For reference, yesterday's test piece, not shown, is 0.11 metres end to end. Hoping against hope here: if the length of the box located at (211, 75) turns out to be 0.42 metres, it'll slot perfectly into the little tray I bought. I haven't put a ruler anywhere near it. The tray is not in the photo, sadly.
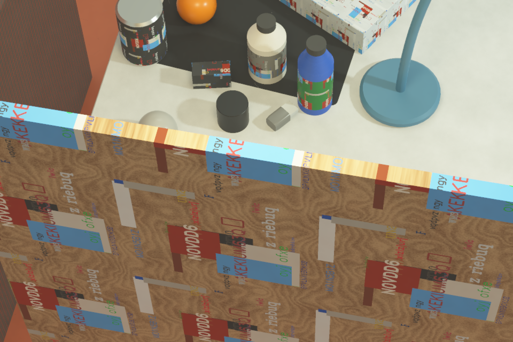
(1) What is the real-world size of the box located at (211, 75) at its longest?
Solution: The span of the box located at (211, 75) along its longest direction is 0.06 metres.
